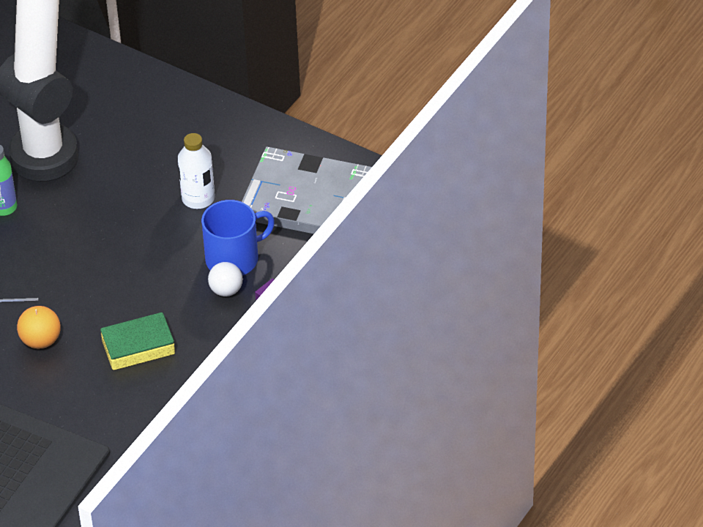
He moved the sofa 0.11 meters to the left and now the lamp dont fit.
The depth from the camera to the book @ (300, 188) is 4.83 meters.
